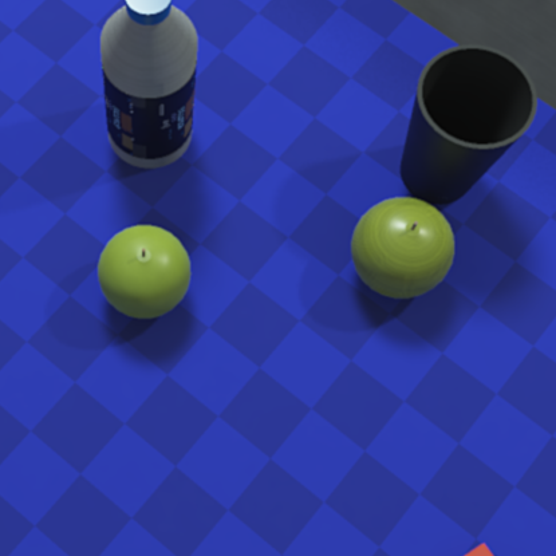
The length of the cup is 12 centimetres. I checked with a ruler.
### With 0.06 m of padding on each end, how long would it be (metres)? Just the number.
0.24

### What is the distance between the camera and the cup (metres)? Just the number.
0.8

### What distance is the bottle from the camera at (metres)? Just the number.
0.719

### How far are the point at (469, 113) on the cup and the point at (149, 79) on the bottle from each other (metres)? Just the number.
0.253

